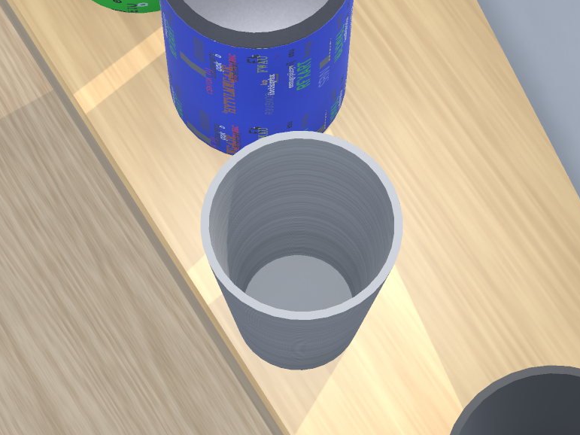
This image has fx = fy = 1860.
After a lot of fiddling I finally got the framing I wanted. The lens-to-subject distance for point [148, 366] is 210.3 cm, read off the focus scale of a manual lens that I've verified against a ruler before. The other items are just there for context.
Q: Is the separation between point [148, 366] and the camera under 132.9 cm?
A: no
